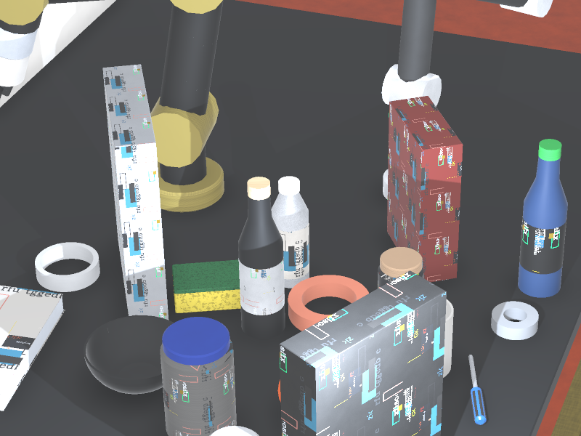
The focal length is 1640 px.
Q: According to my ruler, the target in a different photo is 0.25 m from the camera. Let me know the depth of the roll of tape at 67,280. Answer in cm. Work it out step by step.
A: Real span ≈ 9.0 cm
Endpoints: (35, 271), (99, 263)
Span in pixels = √((99 - 35)² + (271 - 263)²) = 64 px
Distance = focal length × real span / span in pixels = 1640 × 9.0 / 64 = 230.6 cm
